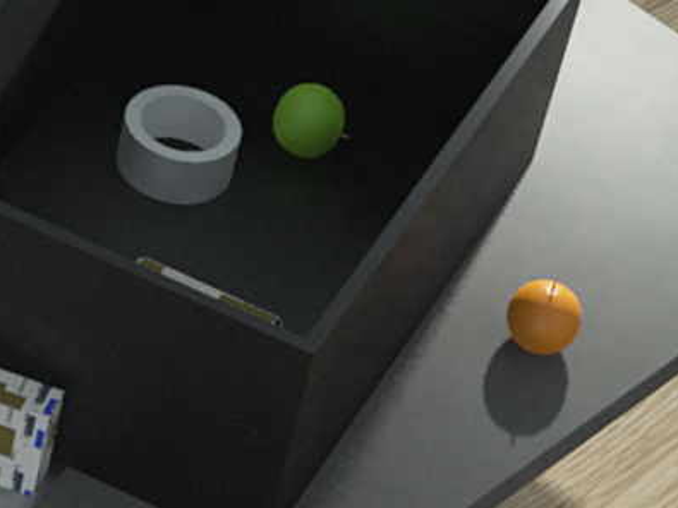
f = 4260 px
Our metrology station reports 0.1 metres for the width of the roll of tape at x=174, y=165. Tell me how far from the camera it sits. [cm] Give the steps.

Real size = 10.0 cm (your figure)
Opposite edges: (123, 132), (233, 157)
Size in pixels = √((233 − 123)² + (157 − 132)²) = 113 px
Distance from the camera = focal length × real size ÷ size in pixels = 4260 × 10.0 ÷ 113 = 377.0 cm
